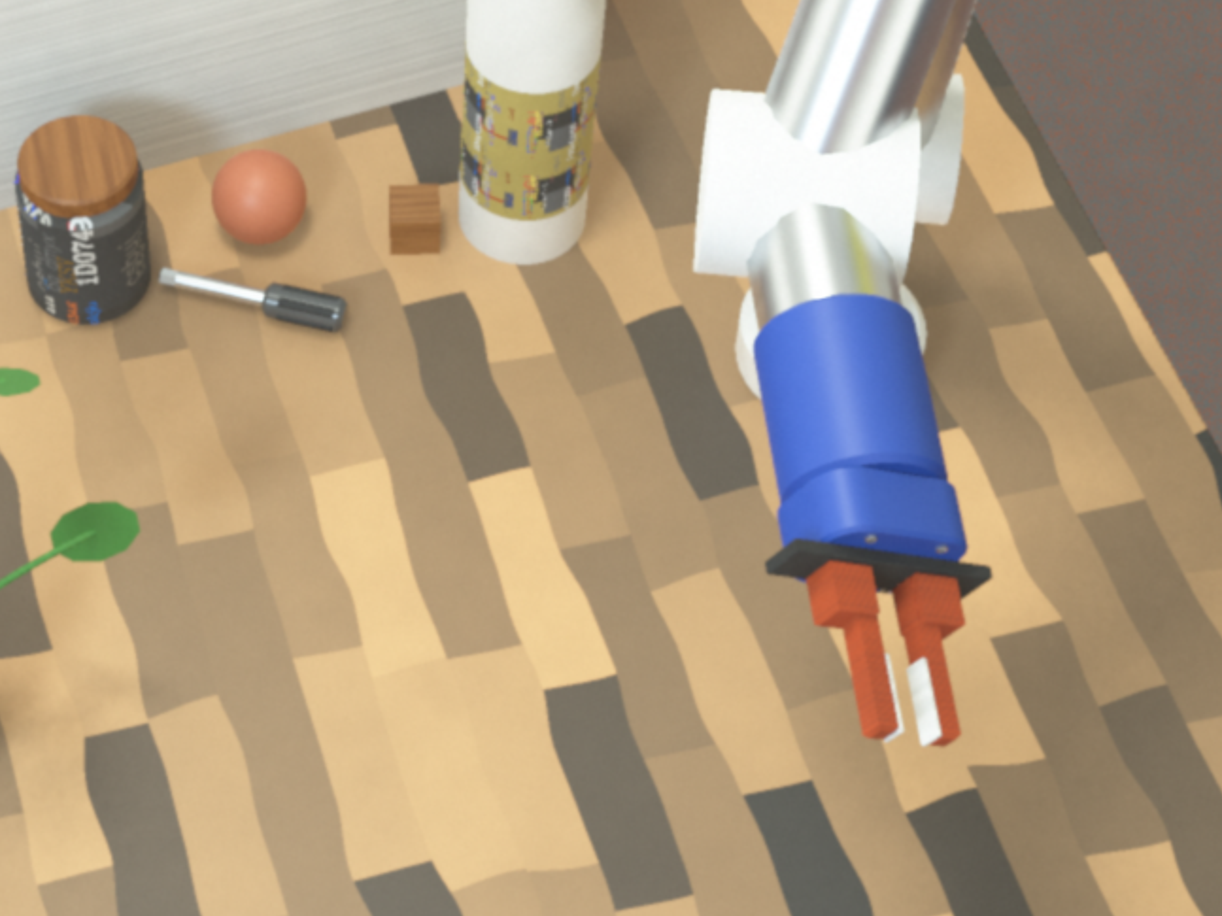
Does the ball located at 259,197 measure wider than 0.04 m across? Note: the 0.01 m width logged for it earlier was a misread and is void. Yep.
